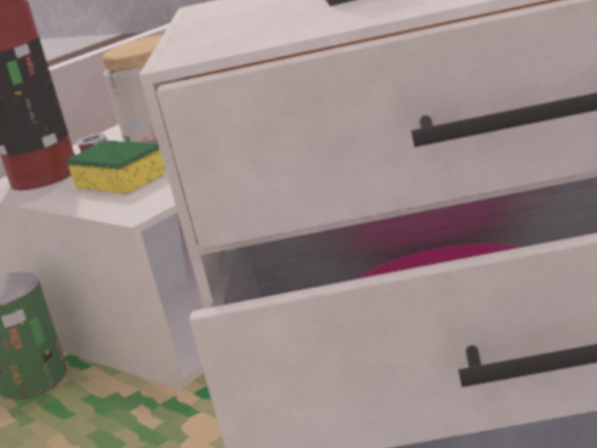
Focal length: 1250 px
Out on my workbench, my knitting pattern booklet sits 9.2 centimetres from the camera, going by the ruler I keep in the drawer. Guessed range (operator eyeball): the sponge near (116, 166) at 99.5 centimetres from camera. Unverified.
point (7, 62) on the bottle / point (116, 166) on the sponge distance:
16.8 centimetres
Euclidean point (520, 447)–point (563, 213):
17.5 centimetres
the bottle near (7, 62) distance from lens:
127.3 centimetres
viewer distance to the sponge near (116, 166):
122.3 centimetres
